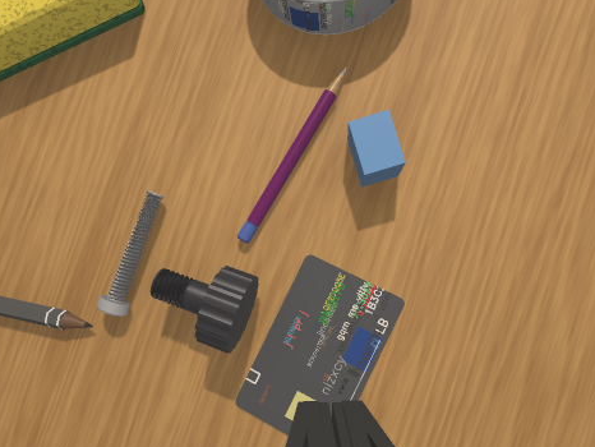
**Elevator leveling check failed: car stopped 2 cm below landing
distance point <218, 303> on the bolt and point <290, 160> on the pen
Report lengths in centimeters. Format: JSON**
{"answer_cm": 8.2}

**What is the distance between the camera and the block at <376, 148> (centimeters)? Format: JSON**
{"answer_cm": 19.8}

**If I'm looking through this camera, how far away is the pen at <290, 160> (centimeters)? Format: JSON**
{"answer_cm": 21.9}

